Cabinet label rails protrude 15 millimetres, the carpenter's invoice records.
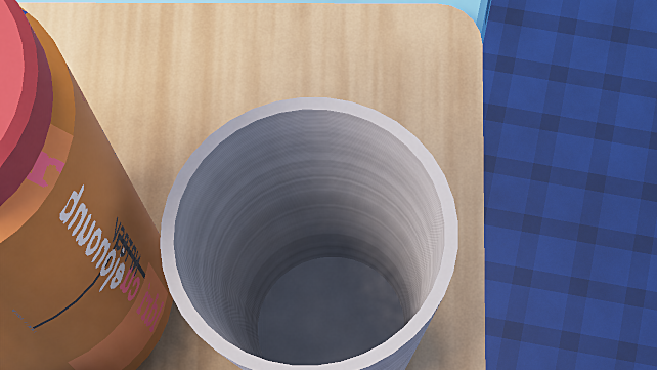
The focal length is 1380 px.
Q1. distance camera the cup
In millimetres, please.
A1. The depth is 377 millimetres.

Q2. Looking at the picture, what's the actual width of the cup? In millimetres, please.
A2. That'd be about 66 millimetres.

